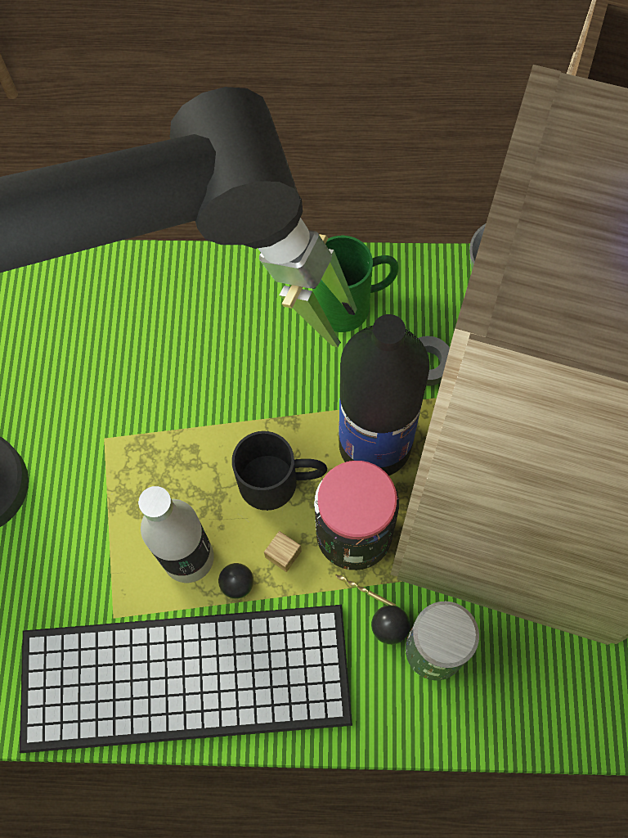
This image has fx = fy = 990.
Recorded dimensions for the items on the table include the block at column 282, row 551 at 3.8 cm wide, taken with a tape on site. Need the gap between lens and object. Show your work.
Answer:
Physical span ≈ 3.8 cm (from the question)
Endpoints: (271, 543), (294, 559)
Apparent span = √((294 - 271)² + (559 - 543)²) = 28 px
Distance from the camera = focal length × physical span / apparent span = 990 × 3.8 / 28 = 134.4 cm
